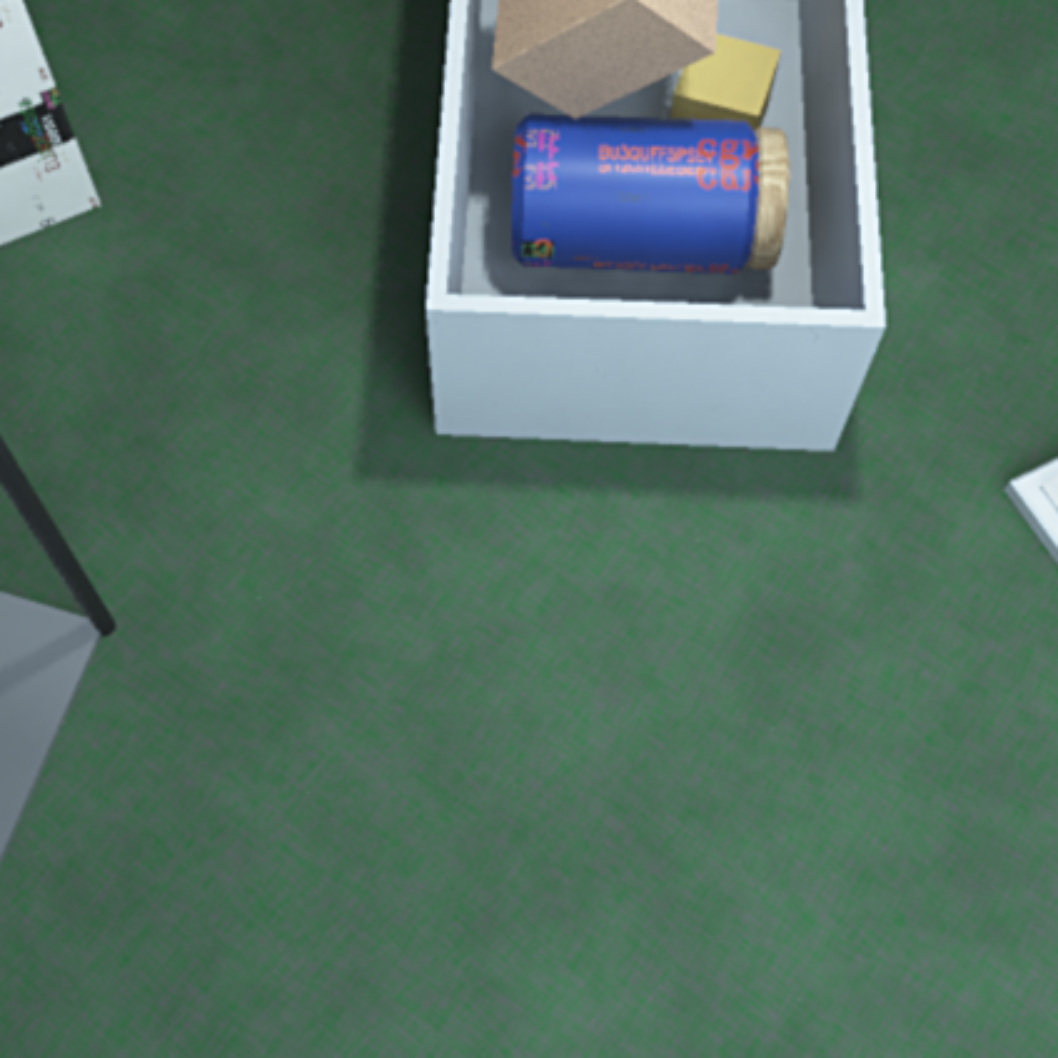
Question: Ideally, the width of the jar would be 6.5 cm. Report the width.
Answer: Something like 7.5 cm.

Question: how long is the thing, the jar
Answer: 13.5 cm or so.

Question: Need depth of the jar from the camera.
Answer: Close to 78.3 cm.

